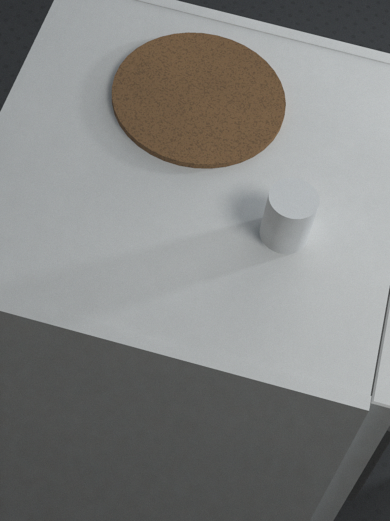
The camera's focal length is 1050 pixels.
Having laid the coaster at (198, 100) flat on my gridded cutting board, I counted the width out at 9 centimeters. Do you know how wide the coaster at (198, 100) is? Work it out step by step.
True size ≈ 9.0 cm (as stated)
Answer: 9.0 cm
